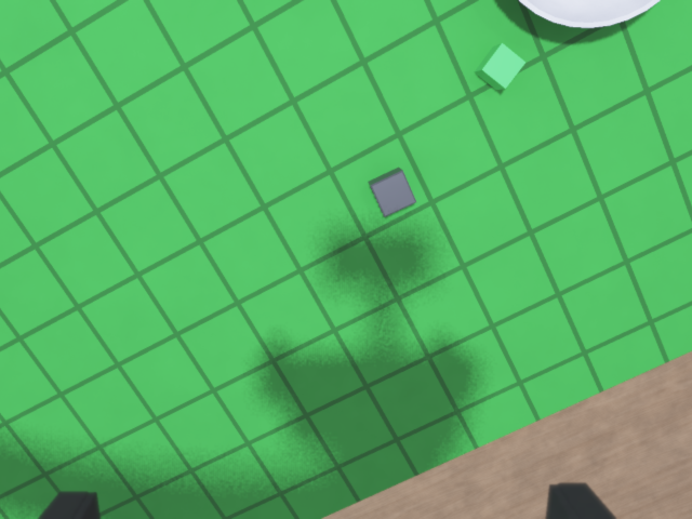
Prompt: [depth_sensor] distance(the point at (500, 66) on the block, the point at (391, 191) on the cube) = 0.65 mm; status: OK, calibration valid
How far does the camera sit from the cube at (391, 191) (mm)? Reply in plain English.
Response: Estimated at 396 mm.

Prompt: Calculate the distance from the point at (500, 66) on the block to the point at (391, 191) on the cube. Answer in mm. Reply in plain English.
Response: About 113 mm, going by the photo. Is 0.65 mm a typo?

